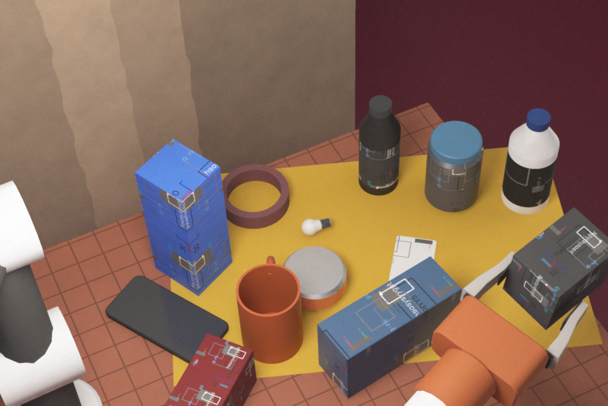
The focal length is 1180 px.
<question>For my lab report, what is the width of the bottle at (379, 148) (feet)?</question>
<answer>0.2</answer>
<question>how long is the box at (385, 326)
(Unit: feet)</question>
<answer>0.6</answer>
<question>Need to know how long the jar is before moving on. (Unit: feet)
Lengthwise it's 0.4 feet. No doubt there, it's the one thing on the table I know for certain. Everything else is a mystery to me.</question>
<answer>0.4</answer>
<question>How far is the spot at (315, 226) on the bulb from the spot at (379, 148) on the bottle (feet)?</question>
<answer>0.4</answer>
